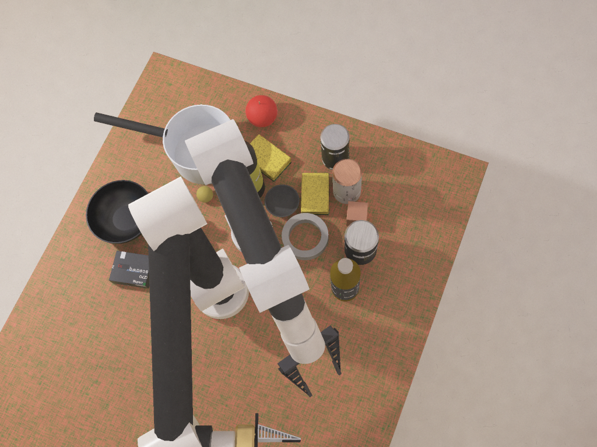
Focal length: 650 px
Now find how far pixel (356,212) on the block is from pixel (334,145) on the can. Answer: Roughly 0.161 m.
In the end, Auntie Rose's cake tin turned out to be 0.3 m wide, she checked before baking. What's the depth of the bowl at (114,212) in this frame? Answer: It's 1.586 m away.
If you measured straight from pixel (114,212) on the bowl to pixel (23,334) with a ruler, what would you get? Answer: Roughly 0.349 m.
